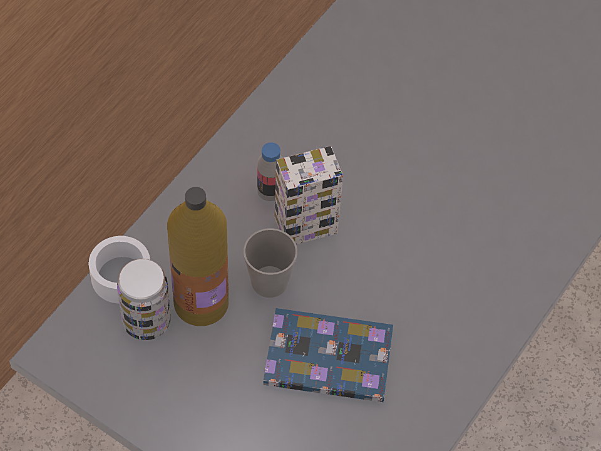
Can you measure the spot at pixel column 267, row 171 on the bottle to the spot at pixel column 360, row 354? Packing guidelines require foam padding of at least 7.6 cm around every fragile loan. About 34 cm
